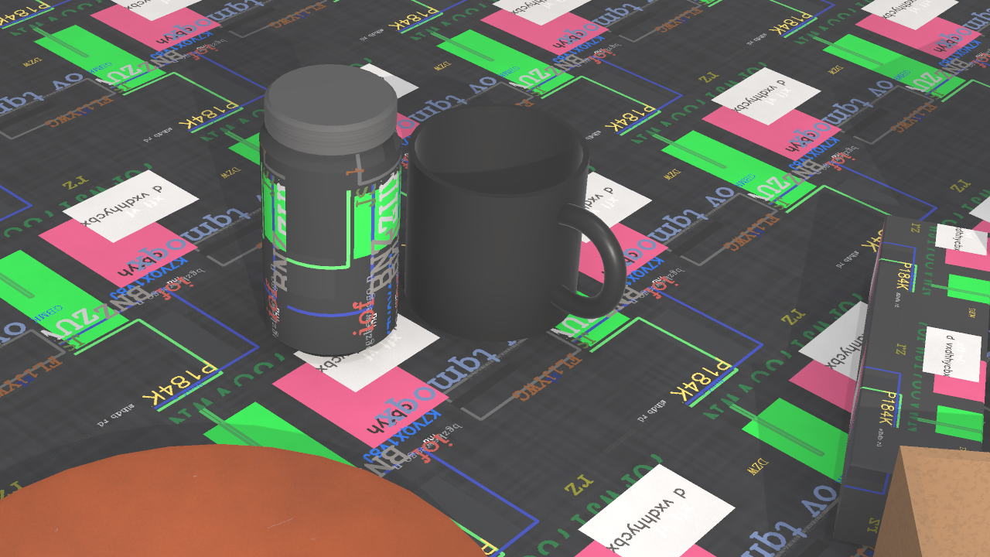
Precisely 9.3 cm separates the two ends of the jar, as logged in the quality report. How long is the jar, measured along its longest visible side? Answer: 9.3 cm.
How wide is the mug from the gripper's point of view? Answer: 6.7 cm.
